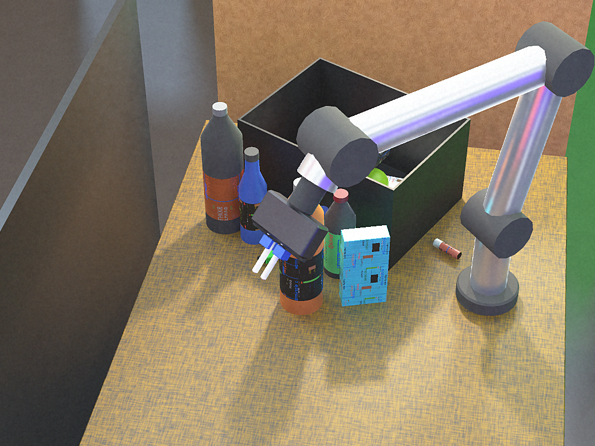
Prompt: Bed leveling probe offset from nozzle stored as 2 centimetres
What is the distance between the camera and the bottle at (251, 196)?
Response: It's 254 centimetres away.

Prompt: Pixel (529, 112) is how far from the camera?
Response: 221 centimetres or so.

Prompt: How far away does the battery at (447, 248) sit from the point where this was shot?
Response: 260 centimetres or so.

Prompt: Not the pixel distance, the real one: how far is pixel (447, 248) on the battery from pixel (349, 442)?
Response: Roughly 56 centimetres in a straight line.

